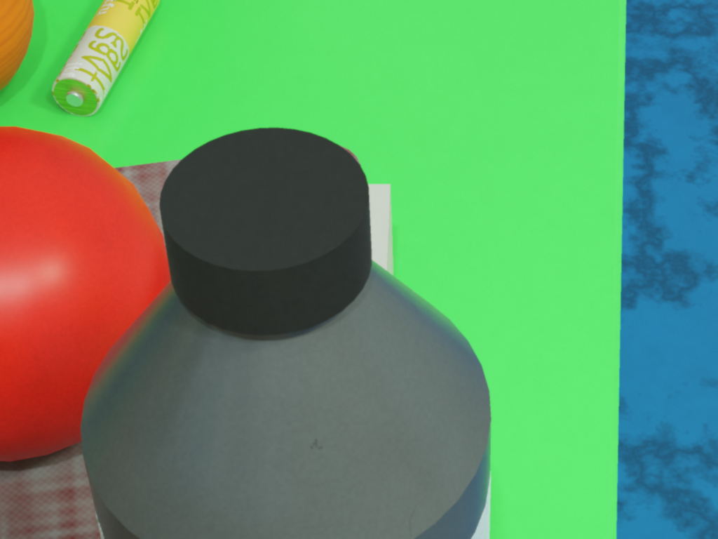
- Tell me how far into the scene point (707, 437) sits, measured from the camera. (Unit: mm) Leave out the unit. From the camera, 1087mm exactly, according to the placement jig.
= 1087
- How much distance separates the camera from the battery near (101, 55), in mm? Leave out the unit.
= 392
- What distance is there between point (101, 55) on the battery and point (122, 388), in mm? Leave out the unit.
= 188
